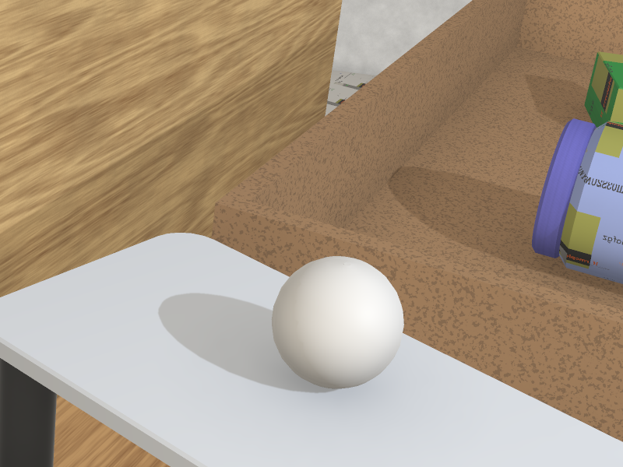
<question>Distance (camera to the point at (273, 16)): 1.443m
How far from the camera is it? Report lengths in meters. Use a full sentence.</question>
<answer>The point at (273, 16) has a depth from the camera of 1.443m.</answer>
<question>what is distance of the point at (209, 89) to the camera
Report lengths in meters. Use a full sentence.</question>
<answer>The camera is separated from the point at (209, 89) by 1.322m.</answer>
